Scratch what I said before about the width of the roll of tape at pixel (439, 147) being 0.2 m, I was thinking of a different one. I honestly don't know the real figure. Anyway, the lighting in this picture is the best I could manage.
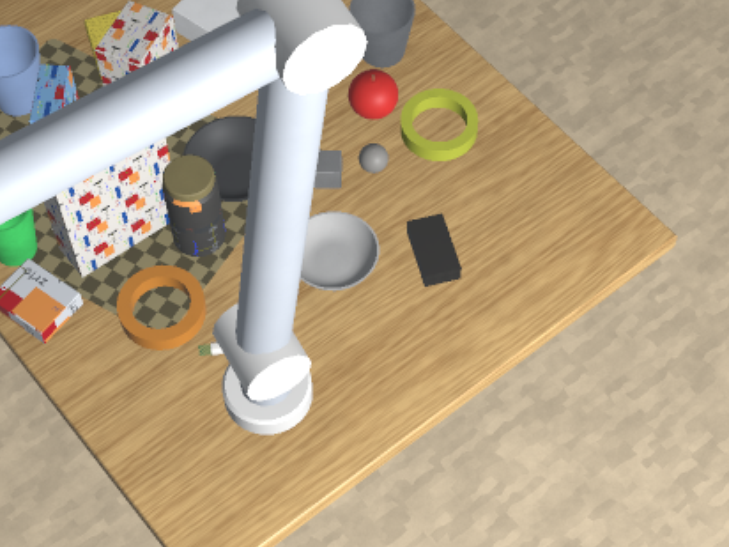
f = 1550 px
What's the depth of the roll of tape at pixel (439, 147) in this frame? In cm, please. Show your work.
True size ≈ 10.2 cm
Endpoints: (400, 124), (476, 124)
Apparent size = 476 - 400 = 76 px
Depth = focal length * true size / apparent size = 1550 * 10.2 / 76 = 208.0 cm
